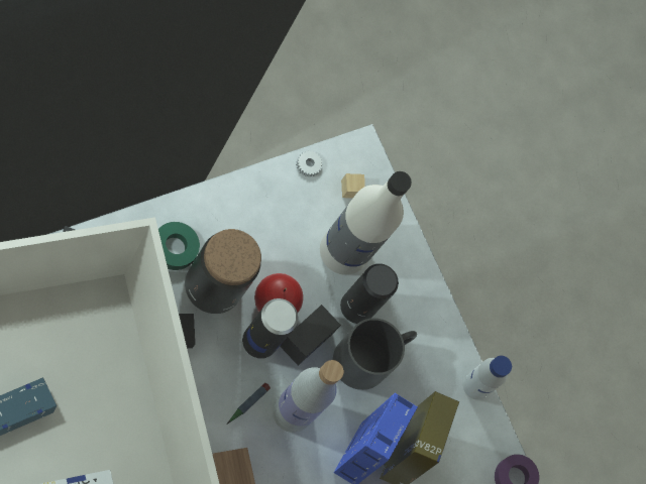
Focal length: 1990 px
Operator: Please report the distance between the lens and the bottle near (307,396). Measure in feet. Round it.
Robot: 9 ft
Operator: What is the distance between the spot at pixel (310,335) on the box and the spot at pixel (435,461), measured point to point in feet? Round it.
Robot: 1 ft
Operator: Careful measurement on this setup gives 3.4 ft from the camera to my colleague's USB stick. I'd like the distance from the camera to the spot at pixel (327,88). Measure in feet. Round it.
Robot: 14 ft
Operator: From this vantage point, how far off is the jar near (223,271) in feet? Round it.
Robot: 9 ft
